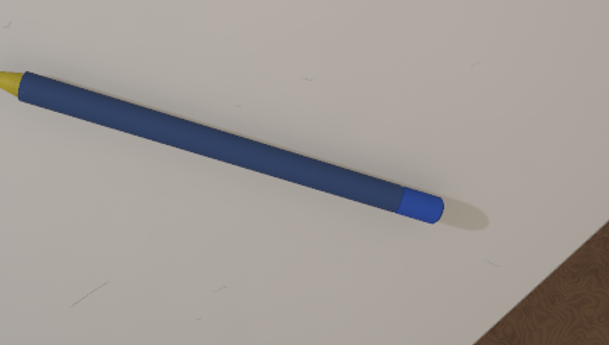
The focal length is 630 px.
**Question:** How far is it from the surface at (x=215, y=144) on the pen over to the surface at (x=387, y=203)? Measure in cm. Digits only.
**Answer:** 5.2

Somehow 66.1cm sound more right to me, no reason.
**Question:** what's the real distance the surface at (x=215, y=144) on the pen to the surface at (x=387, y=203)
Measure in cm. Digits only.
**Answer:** 5.2

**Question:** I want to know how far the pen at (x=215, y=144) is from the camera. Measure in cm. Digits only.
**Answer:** 17.4

